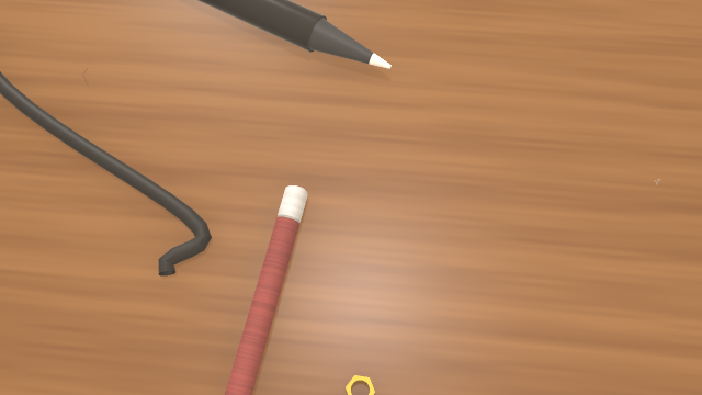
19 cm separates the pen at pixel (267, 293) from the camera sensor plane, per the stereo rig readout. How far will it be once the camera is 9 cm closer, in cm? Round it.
10 cm
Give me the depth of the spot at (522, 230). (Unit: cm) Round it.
20 cm
